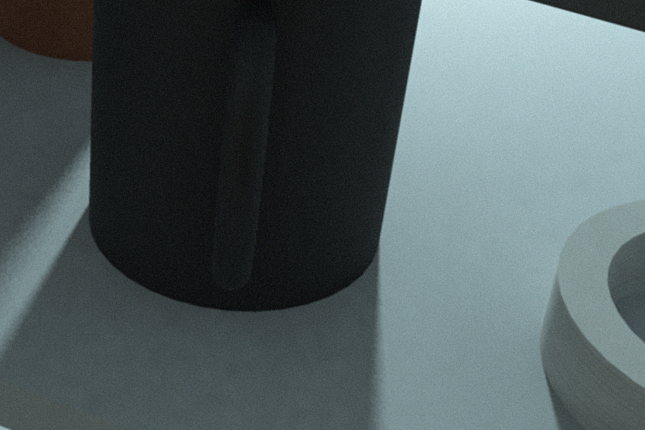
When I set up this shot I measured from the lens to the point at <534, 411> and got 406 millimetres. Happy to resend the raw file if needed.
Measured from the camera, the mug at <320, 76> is 383 millimetres away.
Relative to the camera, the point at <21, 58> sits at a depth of 550 millimetres.
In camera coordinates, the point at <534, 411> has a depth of 406 millimetres.
